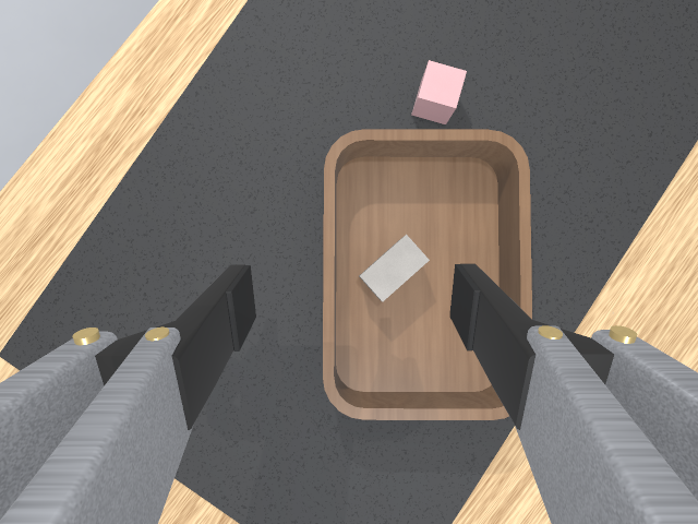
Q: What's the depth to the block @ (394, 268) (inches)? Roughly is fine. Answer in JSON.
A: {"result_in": 10}
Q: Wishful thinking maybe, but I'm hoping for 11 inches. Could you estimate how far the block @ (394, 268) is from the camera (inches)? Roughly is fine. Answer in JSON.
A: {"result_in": 10}
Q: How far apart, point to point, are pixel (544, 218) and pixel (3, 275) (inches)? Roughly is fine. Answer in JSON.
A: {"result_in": 17}
